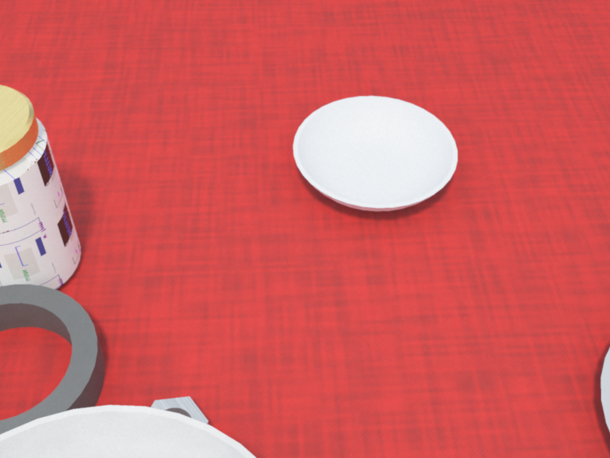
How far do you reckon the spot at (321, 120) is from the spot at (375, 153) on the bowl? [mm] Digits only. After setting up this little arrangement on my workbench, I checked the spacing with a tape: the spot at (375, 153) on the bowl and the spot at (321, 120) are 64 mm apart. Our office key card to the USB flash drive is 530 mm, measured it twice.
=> 64
